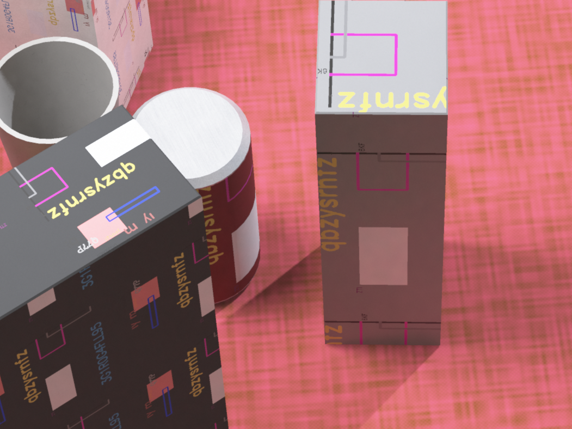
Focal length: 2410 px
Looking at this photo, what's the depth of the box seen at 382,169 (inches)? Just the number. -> 46.6
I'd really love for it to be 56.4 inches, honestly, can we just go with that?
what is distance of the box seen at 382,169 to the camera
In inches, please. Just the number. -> 46.6
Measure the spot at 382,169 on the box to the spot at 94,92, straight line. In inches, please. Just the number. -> 8.6
